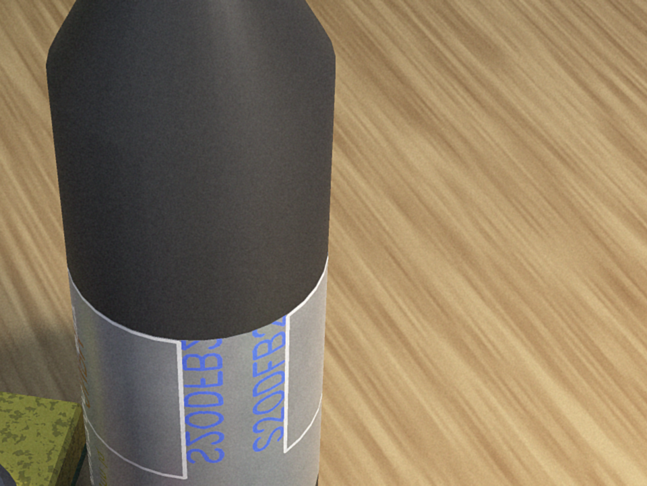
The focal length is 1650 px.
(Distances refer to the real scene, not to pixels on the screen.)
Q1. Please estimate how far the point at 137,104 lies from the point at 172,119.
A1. 11 millimeters.

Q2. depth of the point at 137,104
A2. 468 millimeters.

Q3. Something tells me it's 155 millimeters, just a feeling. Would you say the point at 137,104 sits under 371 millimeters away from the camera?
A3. No.

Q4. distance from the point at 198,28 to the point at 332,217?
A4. 339 millimeters.

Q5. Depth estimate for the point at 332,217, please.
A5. 794 millimeters.

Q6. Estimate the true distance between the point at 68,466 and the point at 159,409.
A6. 122 millimeters.

